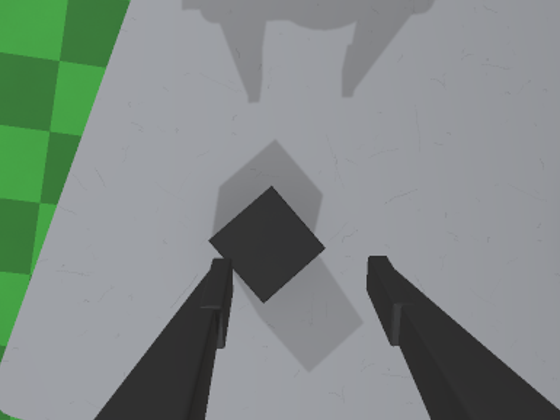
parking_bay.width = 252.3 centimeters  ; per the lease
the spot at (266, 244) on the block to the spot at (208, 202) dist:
6.1 centimeters
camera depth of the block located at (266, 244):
24.8 centimeters
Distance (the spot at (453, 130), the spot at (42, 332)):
28.7 centimeters
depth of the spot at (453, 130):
30.8 centimeters
